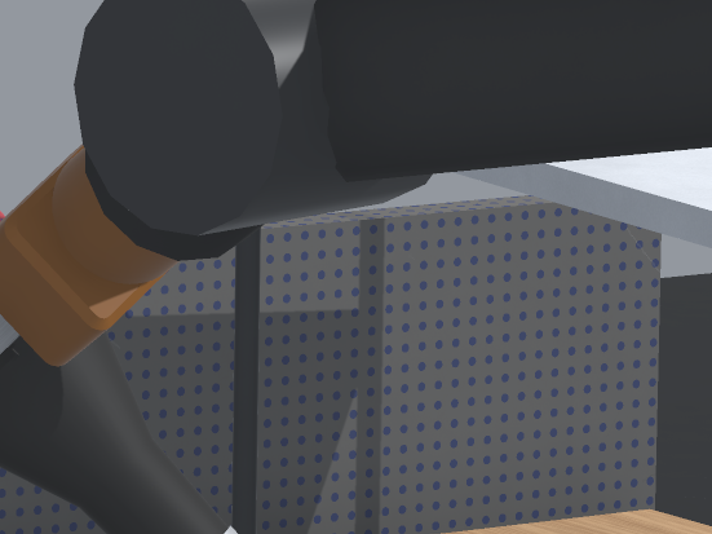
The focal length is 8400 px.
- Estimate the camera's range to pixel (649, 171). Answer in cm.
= 277
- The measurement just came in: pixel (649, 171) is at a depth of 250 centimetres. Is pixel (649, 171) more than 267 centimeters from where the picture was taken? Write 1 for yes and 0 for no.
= 0
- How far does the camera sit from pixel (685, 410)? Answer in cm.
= 691
